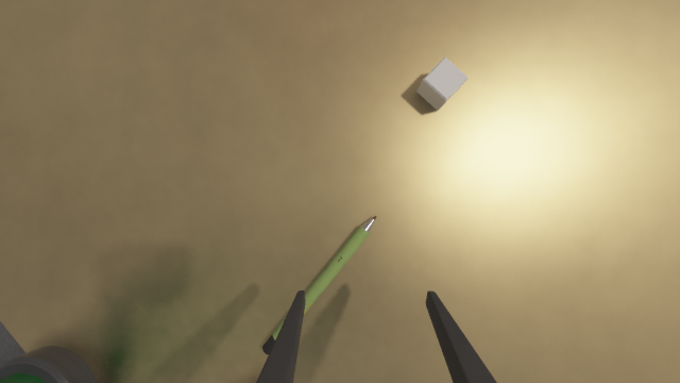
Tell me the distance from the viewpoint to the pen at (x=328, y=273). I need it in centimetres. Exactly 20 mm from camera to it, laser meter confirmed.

About 20 centimeters, going by the photo. Is 20 mm a typo?

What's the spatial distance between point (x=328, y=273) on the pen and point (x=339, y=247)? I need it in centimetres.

2 centimeters

